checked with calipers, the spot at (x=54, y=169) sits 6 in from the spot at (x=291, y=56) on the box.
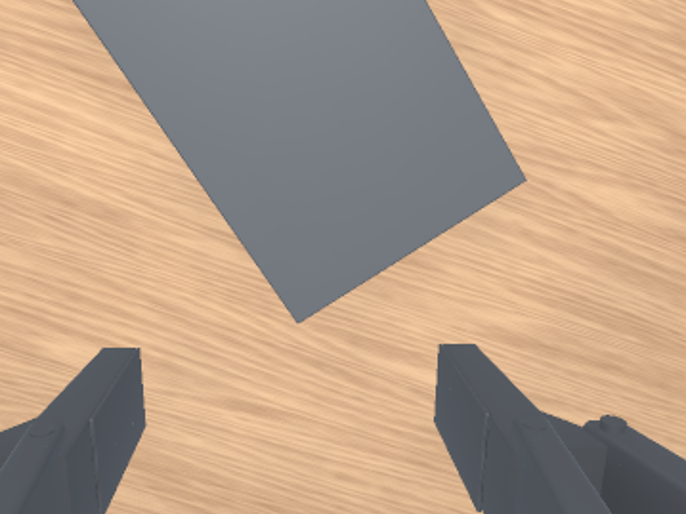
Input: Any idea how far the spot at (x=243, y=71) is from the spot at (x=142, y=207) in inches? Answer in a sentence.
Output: A string stretched from the spot at (x=243, y=71) to the spot at (x=142, y=207) would measure 4.1 in.
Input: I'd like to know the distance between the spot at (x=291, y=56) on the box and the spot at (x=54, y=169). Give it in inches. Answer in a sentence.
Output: From the spot at (x=291, y=56) on the box to the spot at (x=54, y=169) it is 6 in.
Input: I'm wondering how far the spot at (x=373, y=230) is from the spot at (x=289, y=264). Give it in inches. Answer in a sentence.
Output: A string stretched from the spot at (x=289, y=264) to the spot at (x=373, y=230) would measure 1.8 in.
